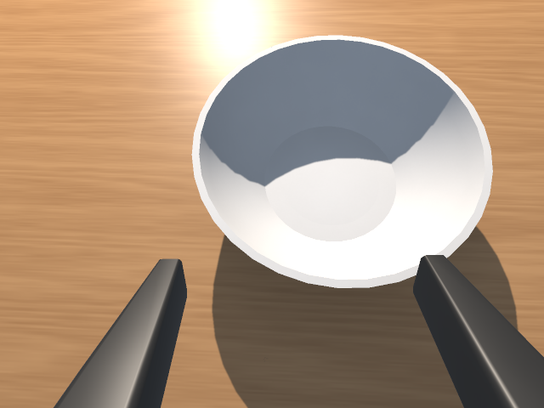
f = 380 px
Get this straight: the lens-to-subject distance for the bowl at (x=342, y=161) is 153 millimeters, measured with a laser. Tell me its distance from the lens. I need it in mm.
153 millimeters
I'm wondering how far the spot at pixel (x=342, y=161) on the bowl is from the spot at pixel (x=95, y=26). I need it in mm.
147 millimeters
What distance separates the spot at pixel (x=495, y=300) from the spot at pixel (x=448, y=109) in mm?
70 millimeters
